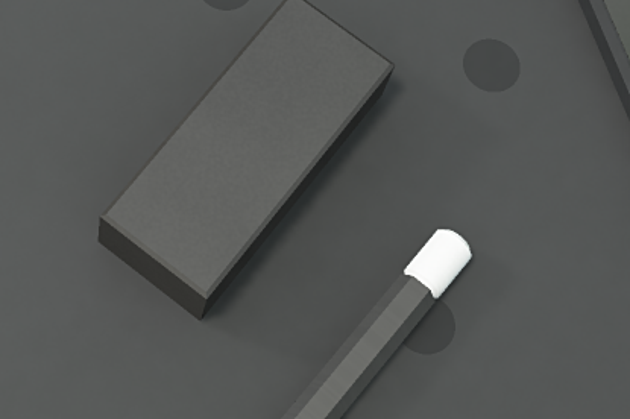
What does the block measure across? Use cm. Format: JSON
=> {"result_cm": 2.5}
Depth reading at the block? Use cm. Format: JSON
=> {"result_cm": 32.7}
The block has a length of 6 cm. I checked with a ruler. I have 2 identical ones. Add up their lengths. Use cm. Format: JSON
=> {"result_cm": 12}
